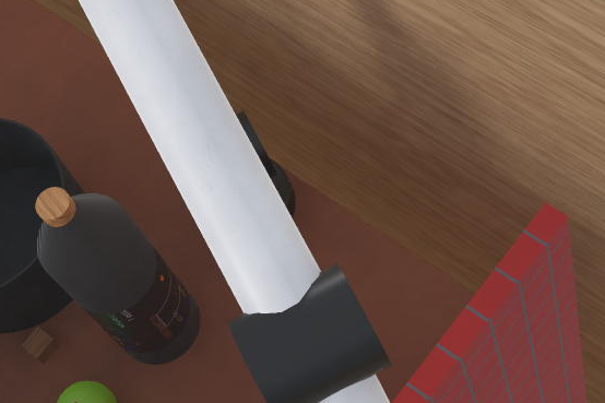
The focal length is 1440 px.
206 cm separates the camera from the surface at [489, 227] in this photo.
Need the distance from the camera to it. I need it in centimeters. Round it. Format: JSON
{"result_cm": 206}

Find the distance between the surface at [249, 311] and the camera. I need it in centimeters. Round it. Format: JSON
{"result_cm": 104}

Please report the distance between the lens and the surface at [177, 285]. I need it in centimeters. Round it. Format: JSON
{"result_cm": 162}

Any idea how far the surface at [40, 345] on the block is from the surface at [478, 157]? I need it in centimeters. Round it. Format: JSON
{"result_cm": 59}

